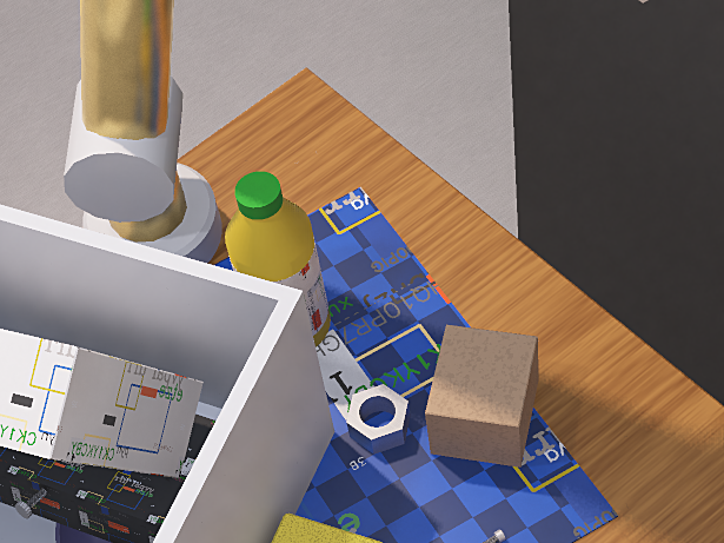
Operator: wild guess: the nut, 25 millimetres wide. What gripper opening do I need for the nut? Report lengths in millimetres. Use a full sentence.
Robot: For the nut, the width is 43 millimetres.
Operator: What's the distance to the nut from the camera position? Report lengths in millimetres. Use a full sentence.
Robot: The nut sits 1152 millimetres from the camera.
